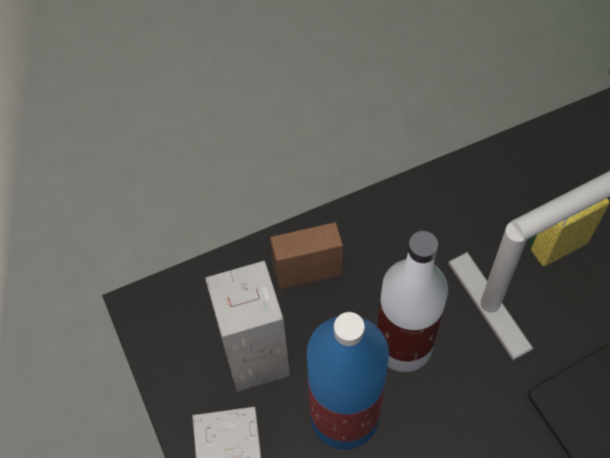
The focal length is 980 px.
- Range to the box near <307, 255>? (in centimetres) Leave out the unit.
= 126.4
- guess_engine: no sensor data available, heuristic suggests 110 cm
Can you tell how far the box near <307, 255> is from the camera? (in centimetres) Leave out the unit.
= 126.4
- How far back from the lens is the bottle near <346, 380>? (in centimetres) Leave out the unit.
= 101.6
